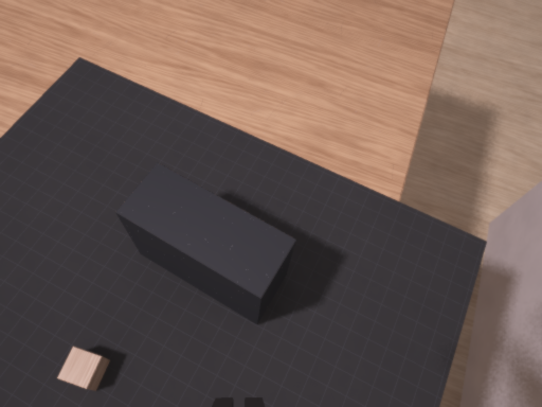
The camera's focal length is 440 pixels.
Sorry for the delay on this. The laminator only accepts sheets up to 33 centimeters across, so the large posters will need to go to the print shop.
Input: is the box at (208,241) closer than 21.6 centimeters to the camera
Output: No
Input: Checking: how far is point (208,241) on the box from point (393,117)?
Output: Around 30.8 centimeters
